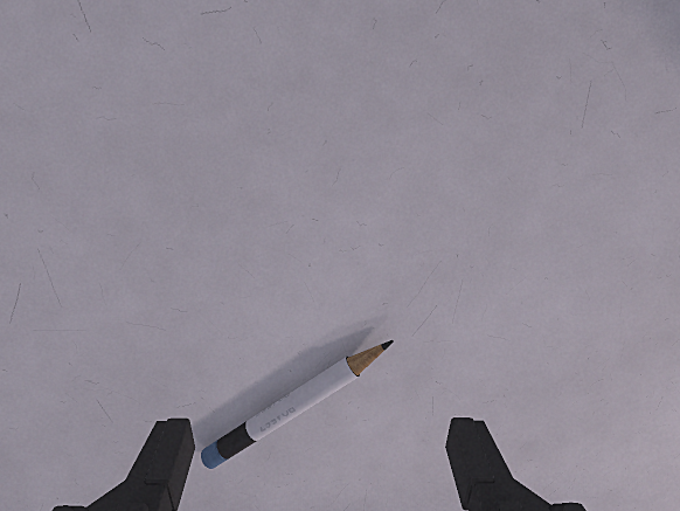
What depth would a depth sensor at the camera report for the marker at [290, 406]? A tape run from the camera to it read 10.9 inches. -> 10.9 inches
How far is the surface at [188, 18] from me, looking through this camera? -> 6.4 inches
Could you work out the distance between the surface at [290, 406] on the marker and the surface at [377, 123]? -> 6.9 inches
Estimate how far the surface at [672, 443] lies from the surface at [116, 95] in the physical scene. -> 21.6 inches
